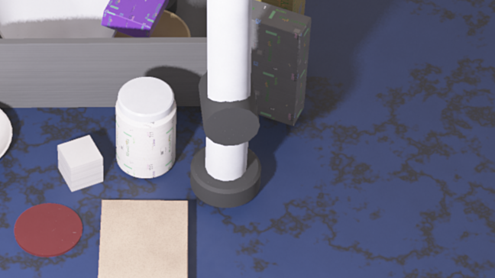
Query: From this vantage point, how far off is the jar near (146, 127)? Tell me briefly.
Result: 7.8 feet or so.
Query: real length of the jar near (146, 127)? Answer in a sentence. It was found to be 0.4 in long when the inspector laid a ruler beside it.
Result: That 0.4 in doesn't fit this picture. I'd estimate 0.4 feet.
